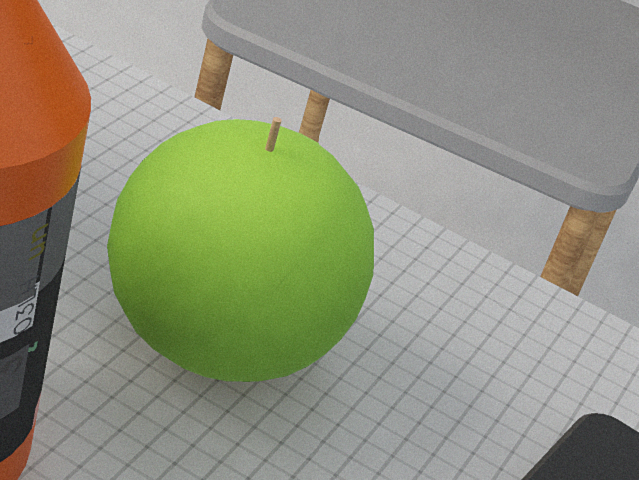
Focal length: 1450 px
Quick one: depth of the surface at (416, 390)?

45.9 cm.

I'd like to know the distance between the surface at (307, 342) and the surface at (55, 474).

7.8 cm.

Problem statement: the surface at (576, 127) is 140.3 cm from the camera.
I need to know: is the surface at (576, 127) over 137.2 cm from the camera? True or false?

True.

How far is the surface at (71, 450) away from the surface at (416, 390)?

11.8 cm.

